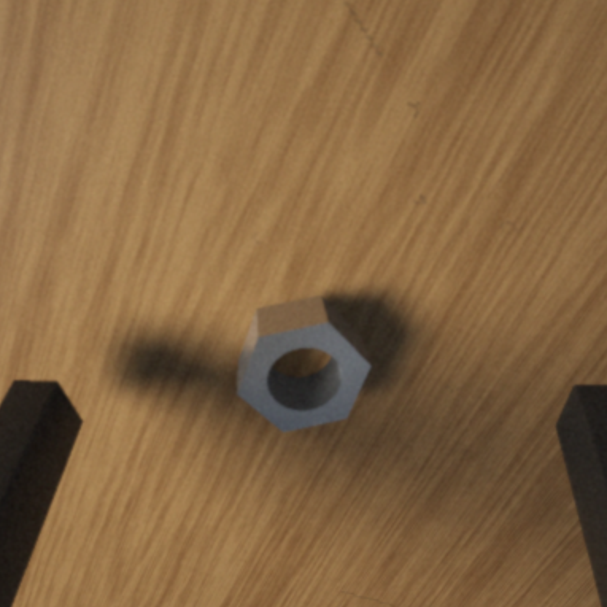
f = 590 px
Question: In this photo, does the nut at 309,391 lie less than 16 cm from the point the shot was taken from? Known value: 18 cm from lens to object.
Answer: No.

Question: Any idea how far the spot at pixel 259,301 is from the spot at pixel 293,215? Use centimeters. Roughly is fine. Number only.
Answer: 3

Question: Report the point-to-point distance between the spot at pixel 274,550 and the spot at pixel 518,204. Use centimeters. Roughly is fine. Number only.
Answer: 15

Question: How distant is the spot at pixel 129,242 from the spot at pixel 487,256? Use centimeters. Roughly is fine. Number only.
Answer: 10

